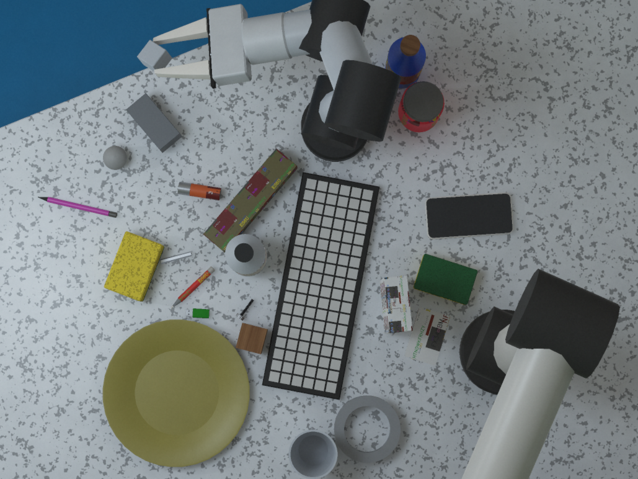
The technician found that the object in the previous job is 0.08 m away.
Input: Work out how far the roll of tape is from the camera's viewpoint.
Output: Around 2.5 m.
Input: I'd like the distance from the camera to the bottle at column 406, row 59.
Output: Around 2.38 m.
